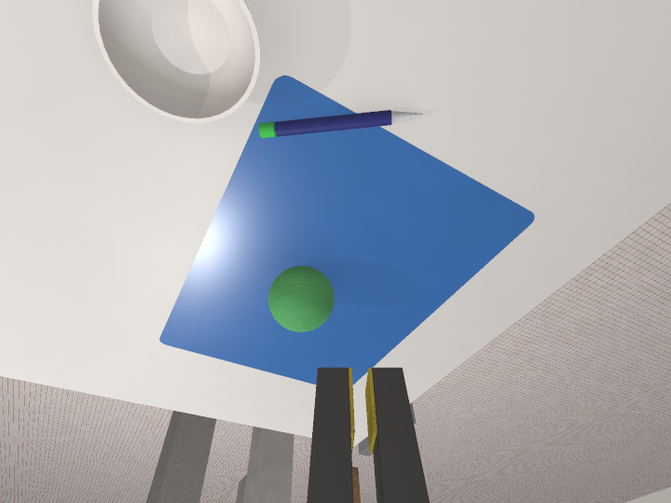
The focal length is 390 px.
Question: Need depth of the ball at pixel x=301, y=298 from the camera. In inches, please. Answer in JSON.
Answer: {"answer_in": 13.7}

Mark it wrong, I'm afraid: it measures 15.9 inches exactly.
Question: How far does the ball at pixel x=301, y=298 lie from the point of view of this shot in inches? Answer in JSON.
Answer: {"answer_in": 15.9}

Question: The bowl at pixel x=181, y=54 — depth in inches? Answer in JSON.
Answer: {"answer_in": 11.8}

